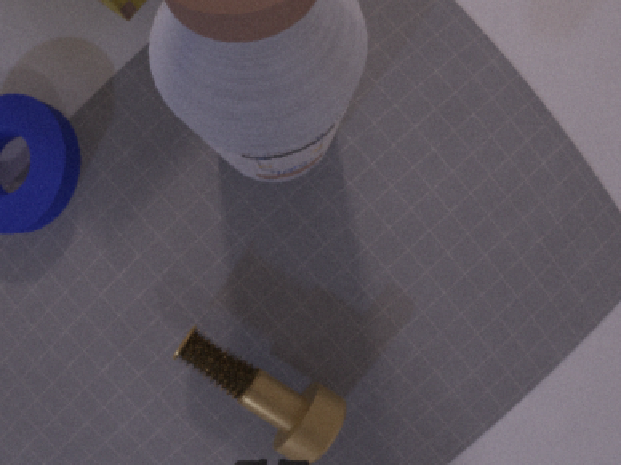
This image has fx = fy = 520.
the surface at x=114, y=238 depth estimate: 24.4cm
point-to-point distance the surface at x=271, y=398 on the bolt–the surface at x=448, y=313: 9.7cm
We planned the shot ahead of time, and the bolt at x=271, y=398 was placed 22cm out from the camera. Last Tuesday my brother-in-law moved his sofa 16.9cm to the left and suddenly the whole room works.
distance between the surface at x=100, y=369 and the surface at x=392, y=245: 16.1cm
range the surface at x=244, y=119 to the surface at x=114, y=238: 15.5cm
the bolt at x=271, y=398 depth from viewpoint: 22cm
